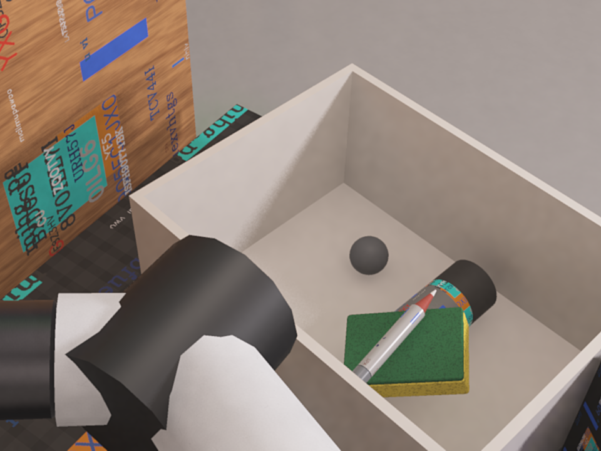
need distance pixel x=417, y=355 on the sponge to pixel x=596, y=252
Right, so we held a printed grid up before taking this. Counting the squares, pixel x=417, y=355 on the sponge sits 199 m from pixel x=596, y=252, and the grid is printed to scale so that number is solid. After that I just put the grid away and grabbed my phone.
It looks closer to 199 mm, so I'd double-check that 199 m.
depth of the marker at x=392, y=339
about 809 mm
